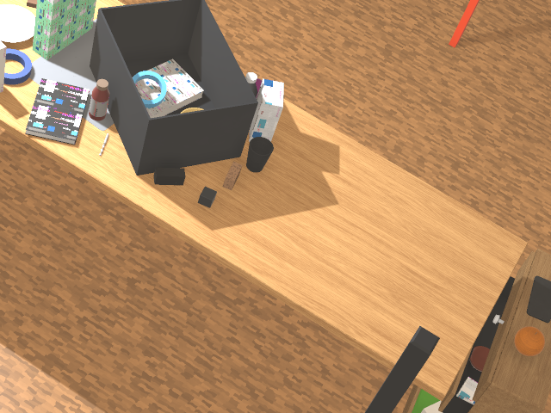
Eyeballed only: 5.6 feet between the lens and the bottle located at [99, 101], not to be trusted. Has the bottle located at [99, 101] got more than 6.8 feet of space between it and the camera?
Yes.
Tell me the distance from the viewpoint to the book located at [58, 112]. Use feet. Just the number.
9.9
